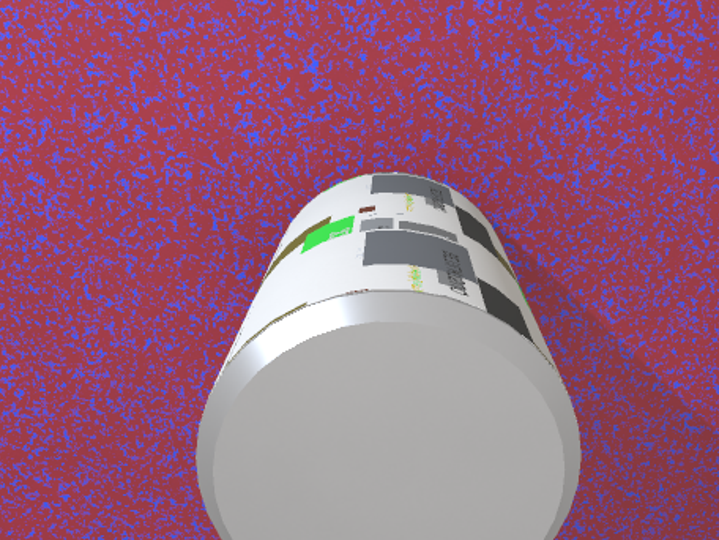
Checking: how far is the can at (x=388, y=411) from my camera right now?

around 138 mm

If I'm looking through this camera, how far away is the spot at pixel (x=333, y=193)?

around 221 mm

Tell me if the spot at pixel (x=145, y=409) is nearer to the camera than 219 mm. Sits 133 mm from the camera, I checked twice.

yes

